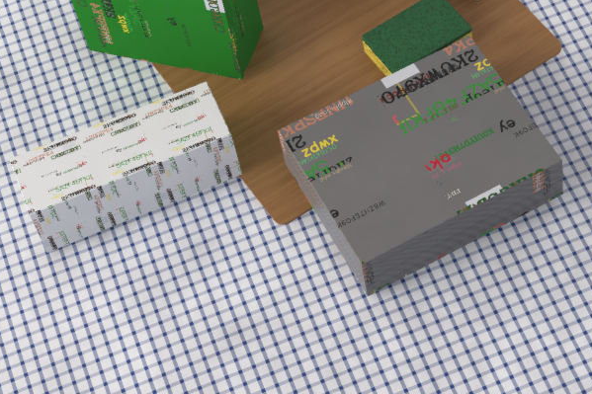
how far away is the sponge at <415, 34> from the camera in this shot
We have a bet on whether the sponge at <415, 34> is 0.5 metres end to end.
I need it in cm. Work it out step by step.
True span ~ 9.4 cm
Opposite edges: (374, 61), (456, 13)
Span in the image = sqrt((456 - 374)**2 + (61 - 13)**2) = 95 px
Focal length ~ 1820 px
Depth = focal length * true span / span in the image = 1820 * 9.4 / 95 = 180.1 cm
